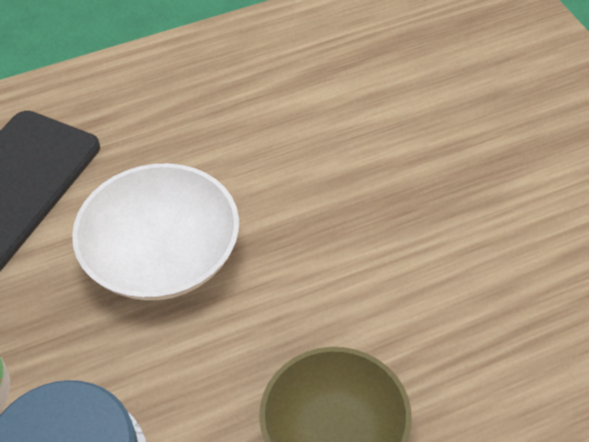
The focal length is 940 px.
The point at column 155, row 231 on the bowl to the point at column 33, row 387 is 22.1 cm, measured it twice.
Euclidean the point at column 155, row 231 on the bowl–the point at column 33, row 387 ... 22.1 cm
